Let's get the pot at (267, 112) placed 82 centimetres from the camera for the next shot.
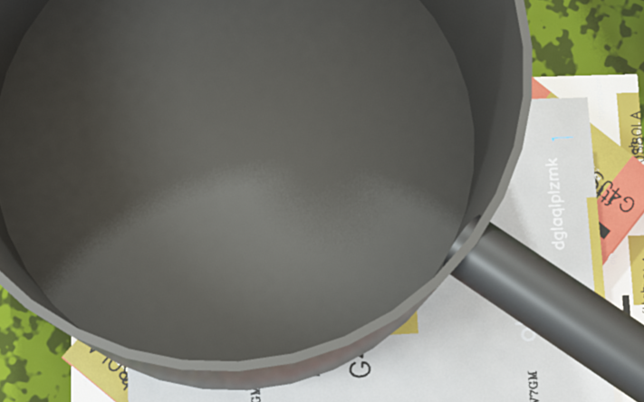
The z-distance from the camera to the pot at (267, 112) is 60.8 centimetres.
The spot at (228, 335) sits 59 centimetres from the camera.
